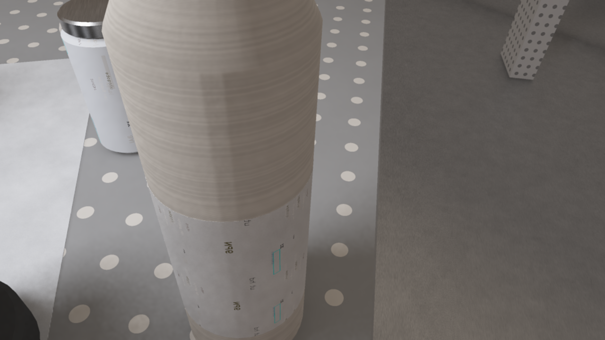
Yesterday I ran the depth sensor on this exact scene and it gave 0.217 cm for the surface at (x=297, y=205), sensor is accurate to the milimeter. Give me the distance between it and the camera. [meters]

That 0.217 cm doesn't fit this picture. I'd estimate 0.217 metres.

